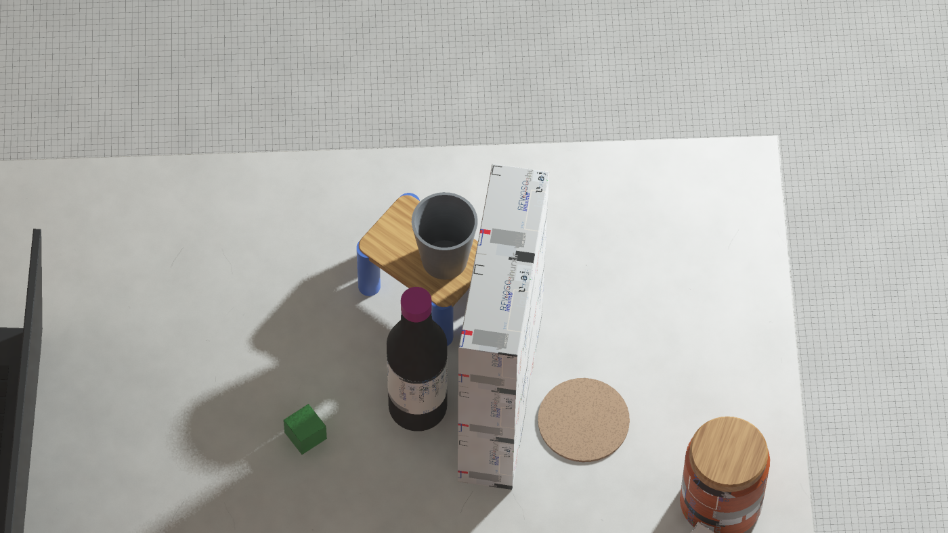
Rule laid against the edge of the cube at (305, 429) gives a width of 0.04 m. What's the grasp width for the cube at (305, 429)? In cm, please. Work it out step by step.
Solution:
Real size = 4.0 cm (your figure)
There's nothing to calculate: the width is 4.0 cm.
